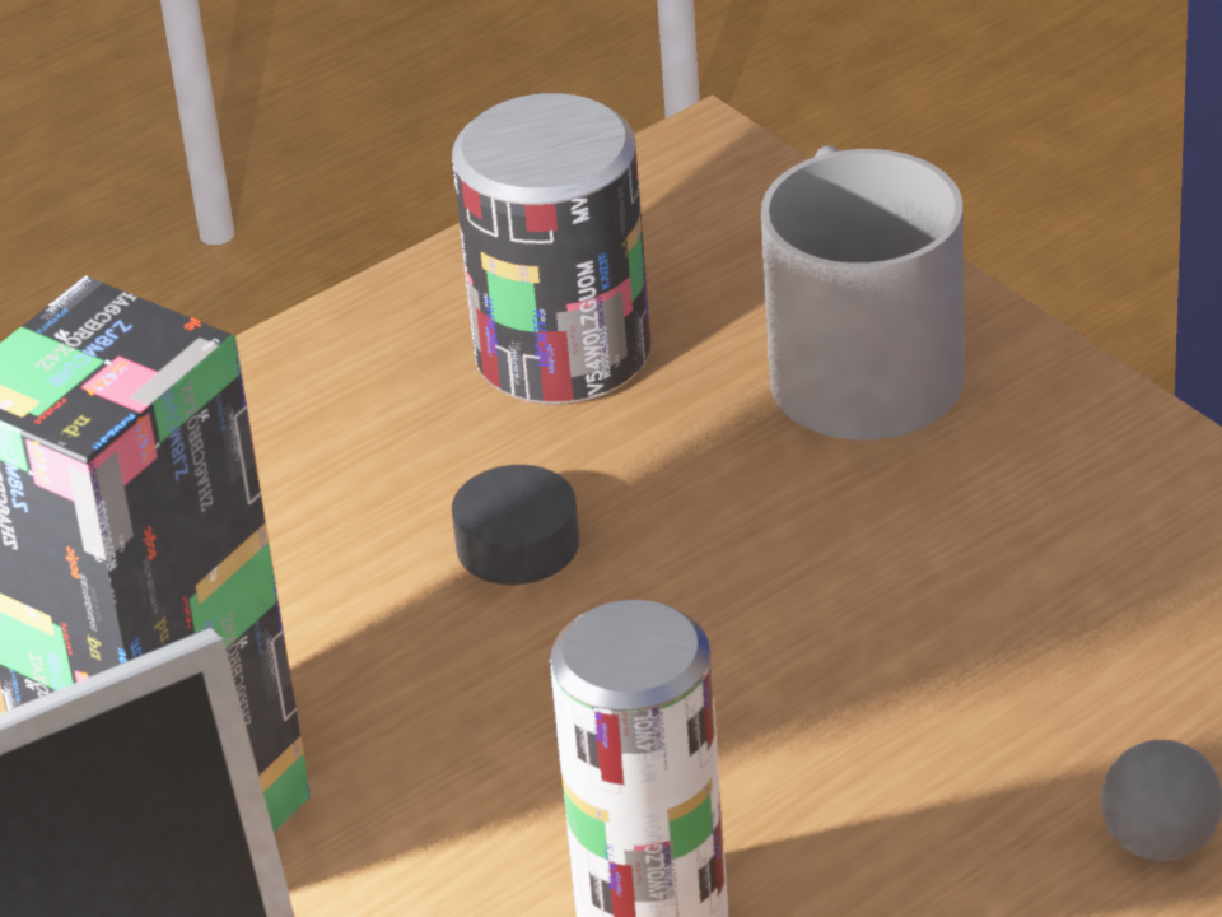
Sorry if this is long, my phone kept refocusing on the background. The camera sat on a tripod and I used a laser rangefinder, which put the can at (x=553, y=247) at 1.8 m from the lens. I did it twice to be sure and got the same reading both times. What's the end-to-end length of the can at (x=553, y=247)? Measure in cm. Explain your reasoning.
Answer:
Depth ≈ 180.0 cm (from the question)
Edges: (539, 95), (565, 403)
Span in the image = sqrt((565 - 539)^2 + (403 - 95)^2) = 309 px
Focal length ≈ 3840 px
Actual span = depth * span in the image / focal length = 180.0 * 309 / 3840 = 14.5 cm
